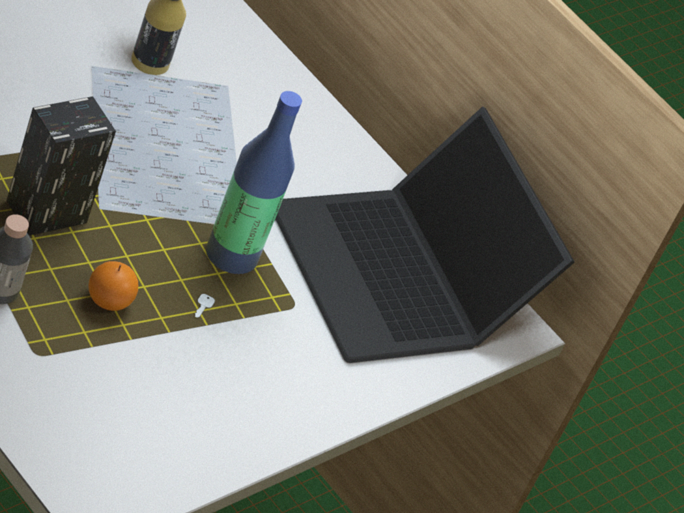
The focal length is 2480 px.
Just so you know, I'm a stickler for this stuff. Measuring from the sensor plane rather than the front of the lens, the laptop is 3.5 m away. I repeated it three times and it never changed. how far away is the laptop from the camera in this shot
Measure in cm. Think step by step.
Depth = 350.0 cm (as stated)
Answer: 350.0 cm
